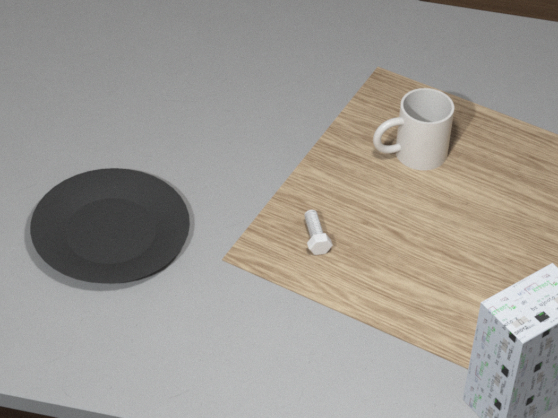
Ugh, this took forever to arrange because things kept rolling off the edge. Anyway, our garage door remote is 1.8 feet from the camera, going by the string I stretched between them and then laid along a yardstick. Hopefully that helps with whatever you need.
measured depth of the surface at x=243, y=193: 6.1 feet
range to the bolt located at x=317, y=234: 5.8 feet
